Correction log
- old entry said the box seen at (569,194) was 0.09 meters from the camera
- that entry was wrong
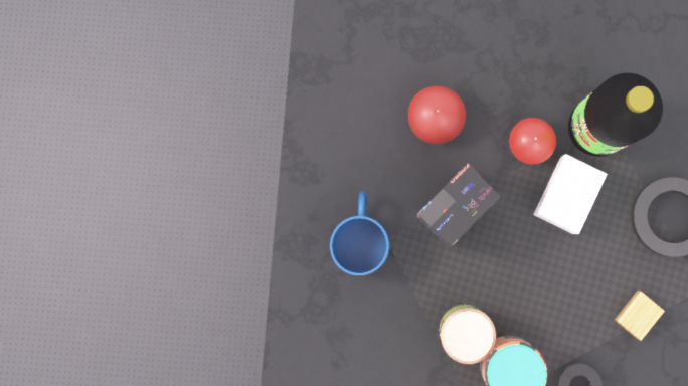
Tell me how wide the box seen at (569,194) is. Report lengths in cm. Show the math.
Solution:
Depth ≈ 155.7 cm
Endpoints: (548, 184), (591, 204)
Size in pixels = √((591 − 548)² + (204 − 184)²) = 47 px
Focal length ≈ 1100 px
Actual size = depth × size in pixels ÷ focal length = 155.7 × 47 ÷ 1100 = 6.7 cm
